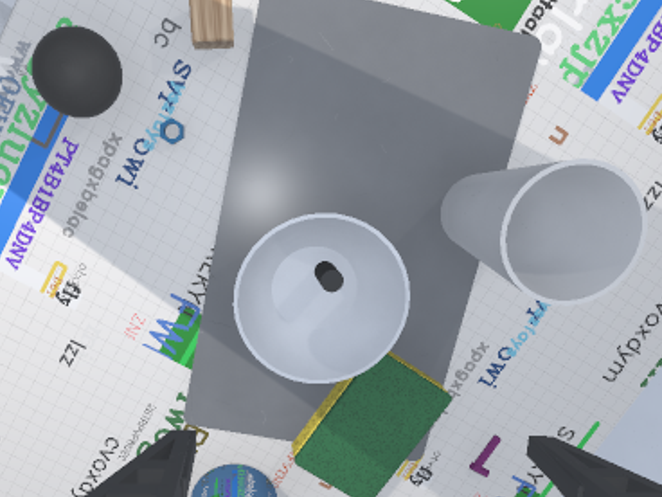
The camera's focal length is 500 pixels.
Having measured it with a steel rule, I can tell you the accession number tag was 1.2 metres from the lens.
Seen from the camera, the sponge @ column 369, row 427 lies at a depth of 0.4 metres.
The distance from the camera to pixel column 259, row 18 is 0.35 metres.
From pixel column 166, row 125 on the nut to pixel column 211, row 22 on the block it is 0.07 metres.
